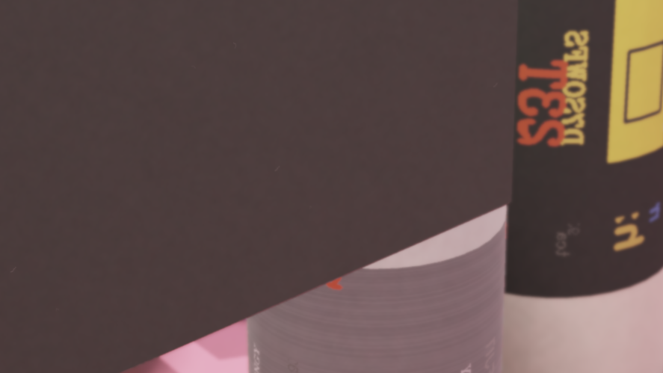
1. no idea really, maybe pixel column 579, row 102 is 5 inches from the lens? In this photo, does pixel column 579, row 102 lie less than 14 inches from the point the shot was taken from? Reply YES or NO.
NO
